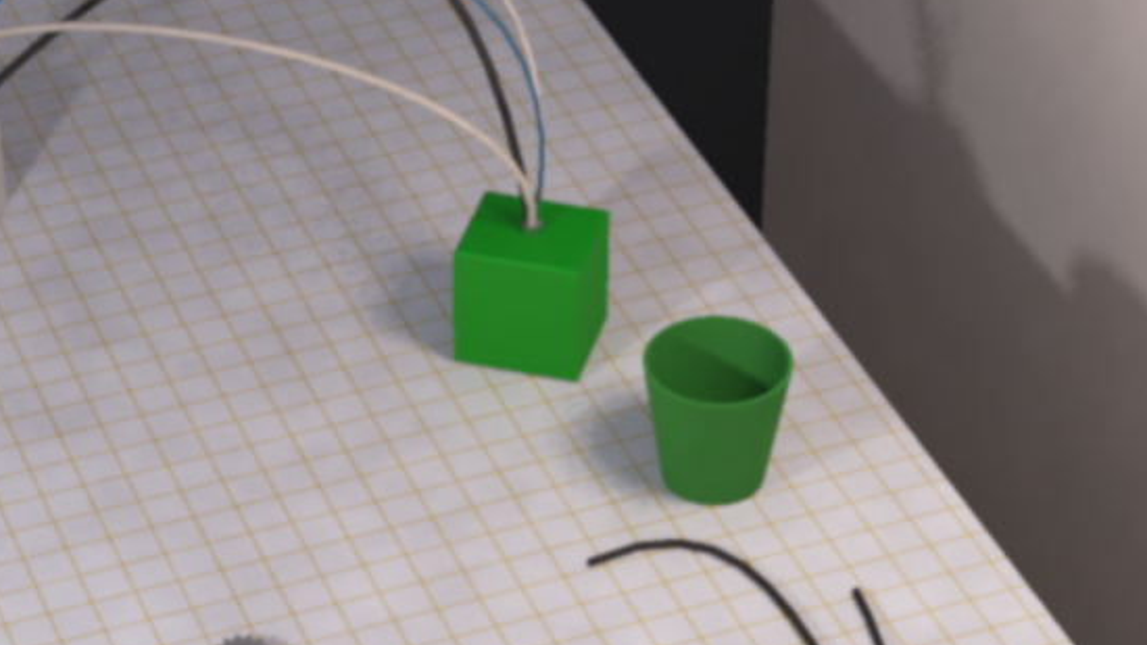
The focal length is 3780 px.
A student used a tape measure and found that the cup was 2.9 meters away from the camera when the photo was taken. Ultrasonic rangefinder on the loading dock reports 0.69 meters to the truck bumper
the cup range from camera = 2.9 meters
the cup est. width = 0.1 meters
